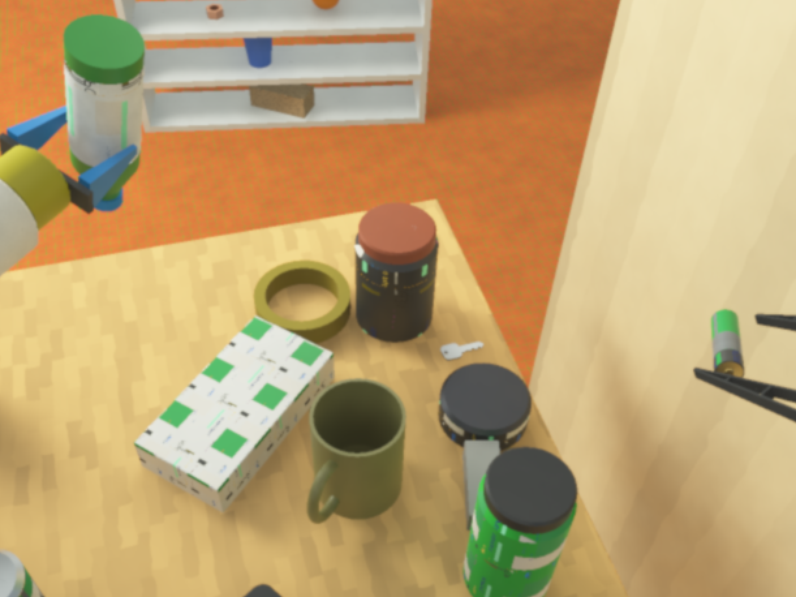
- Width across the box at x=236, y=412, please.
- Close to 97mm.
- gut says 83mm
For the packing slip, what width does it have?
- 97mm wide.
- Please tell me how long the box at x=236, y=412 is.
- It's about 182mm long.
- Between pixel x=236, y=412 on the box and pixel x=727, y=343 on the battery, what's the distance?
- Straight line: 418mm.
